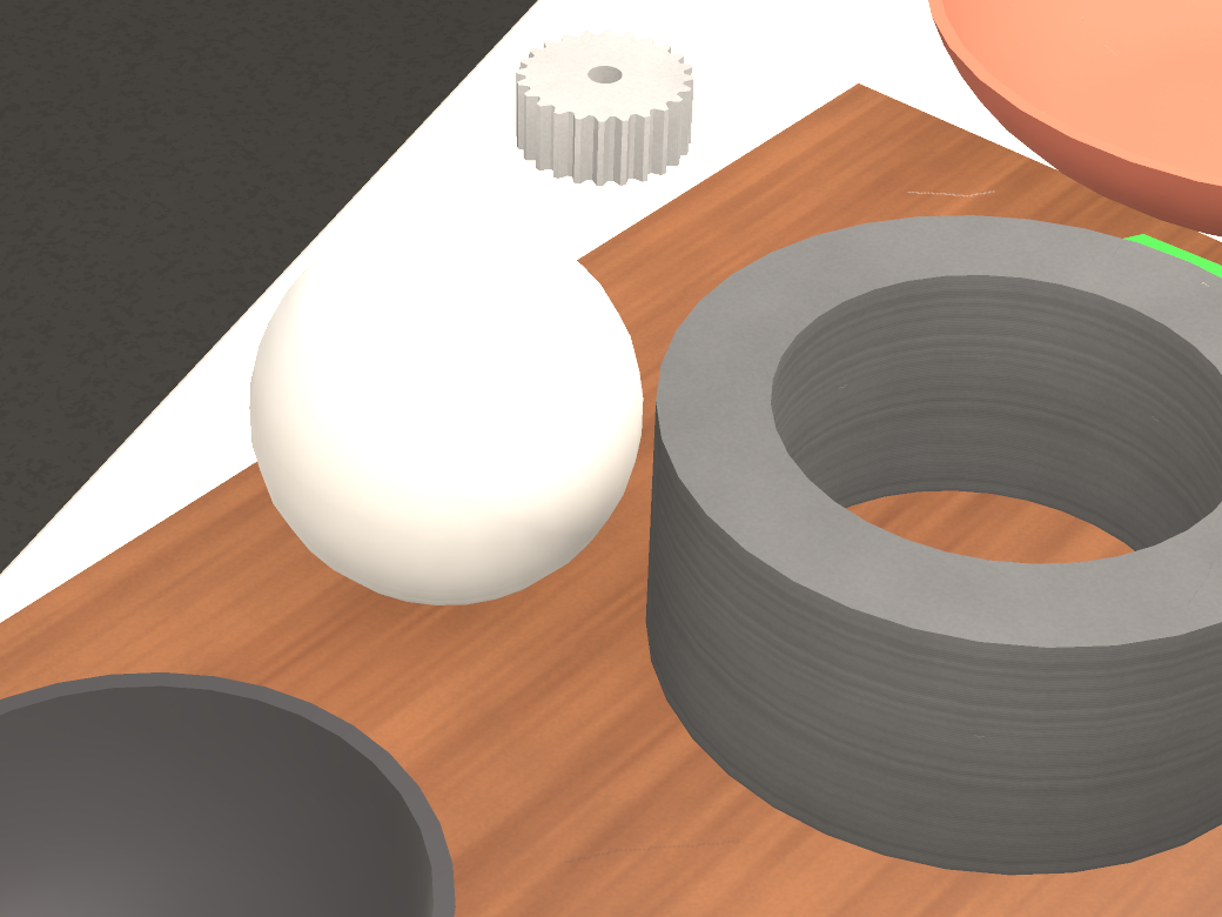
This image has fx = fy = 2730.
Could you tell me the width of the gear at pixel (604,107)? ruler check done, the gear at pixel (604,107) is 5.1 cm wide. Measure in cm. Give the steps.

Real size = 5.1 cm (as stated)
No estimate is needed, so the answer is 5.1 cm.
